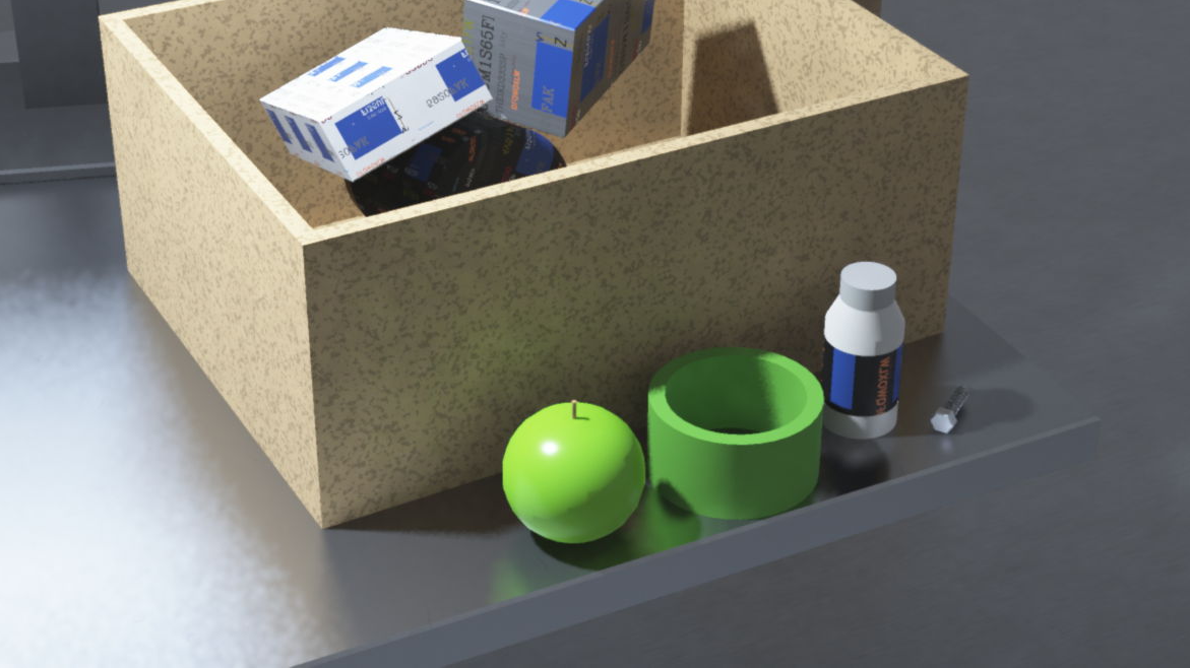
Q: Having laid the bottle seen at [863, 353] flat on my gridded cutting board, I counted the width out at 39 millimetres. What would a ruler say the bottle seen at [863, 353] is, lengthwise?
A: It's 91 millimetres long.
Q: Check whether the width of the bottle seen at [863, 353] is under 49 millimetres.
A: Yep
